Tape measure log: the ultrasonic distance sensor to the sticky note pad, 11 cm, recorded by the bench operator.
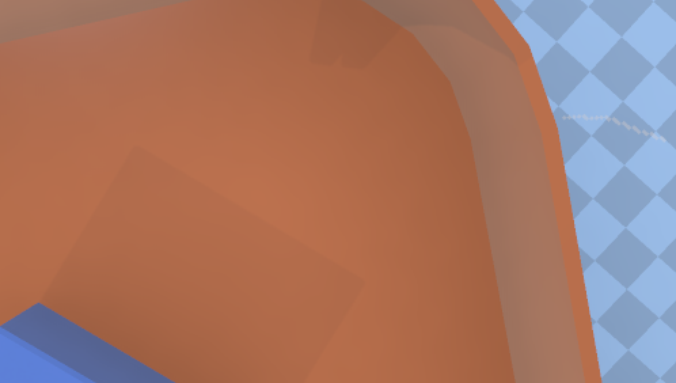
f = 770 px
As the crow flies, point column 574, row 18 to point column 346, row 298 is 6.8 cm.
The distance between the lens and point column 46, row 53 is 14.4 cm.
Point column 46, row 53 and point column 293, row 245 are 6 cm apart.
